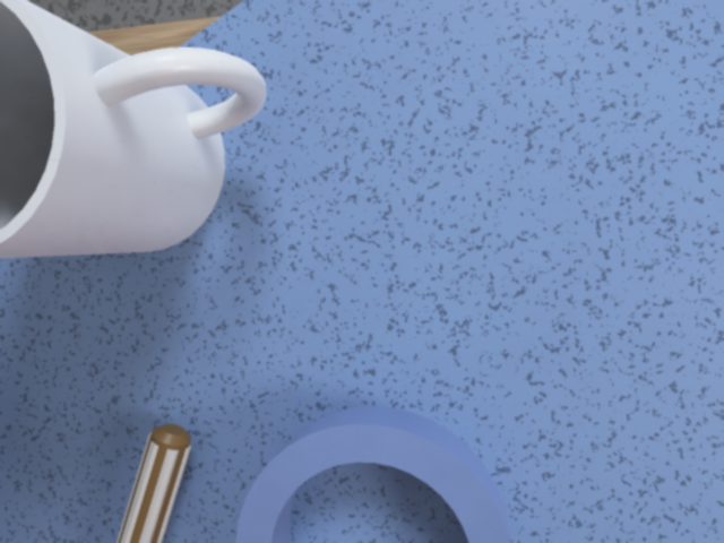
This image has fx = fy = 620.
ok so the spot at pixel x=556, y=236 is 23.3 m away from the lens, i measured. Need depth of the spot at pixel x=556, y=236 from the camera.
Roughly 23.3 cm. The 23.3 m figure must have the wrong number or unit.
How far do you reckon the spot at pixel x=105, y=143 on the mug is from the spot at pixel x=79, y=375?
approximately 13.9 cm
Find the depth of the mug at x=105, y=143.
approximately 17.3 cm
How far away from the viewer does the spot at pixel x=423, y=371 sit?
approximately 24.5 cm
